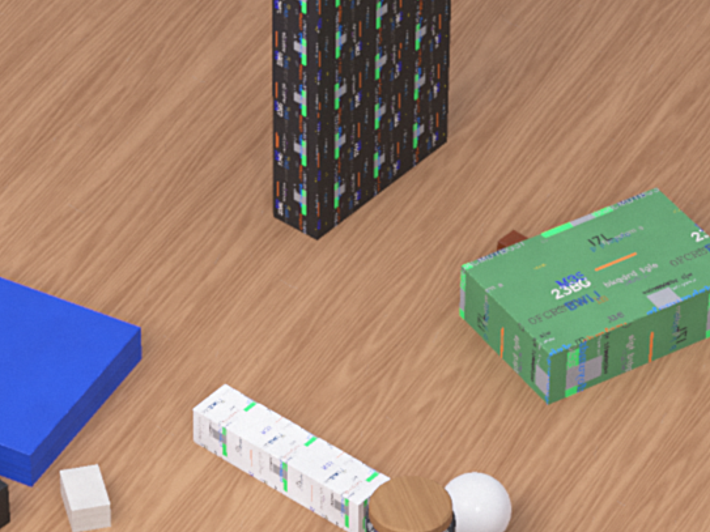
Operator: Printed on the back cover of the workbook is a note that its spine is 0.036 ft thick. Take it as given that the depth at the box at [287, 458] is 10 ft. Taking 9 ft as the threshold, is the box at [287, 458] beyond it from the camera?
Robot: Yes
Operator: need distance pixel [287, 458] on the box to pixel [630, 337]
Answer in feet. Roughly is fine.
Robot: I get 1 ft.
